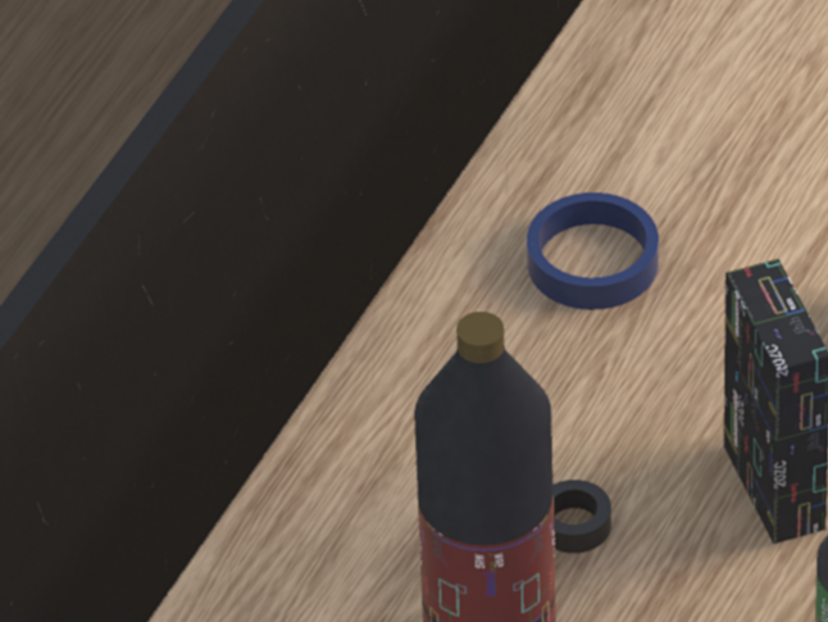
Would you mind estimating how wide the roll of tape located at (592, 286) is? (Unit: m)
Roughly 0.09 meters.
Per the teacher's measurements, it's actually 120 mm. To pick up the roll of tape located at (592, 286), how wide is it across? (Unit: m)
0.12 meters.
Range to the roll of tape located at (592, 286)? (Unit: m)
Roughly 5.7 meters.
